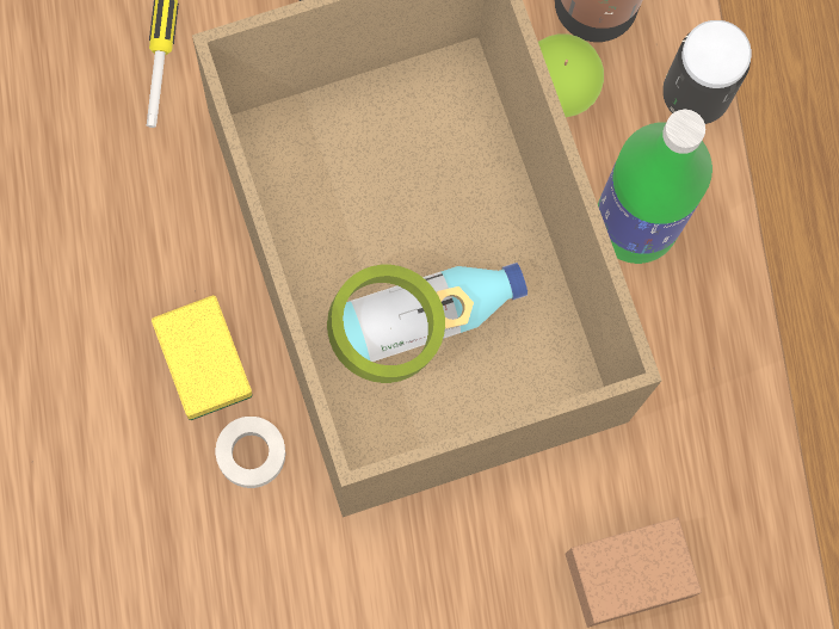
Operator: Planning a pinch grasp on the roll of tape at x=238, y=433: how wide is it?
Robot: 6 cm
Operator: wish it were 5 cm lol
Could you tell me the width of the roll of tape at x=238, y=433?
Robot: 6 cm
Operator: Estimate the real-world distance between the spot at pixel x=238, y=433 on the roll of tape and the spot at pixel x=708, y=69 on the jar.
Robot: 50 cm
